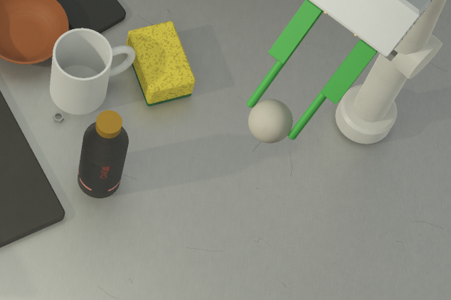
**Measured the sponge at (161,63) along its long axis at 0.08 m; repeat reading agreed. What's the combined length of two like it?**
0.16 m

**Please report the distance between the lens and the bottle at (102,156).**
1.21 m

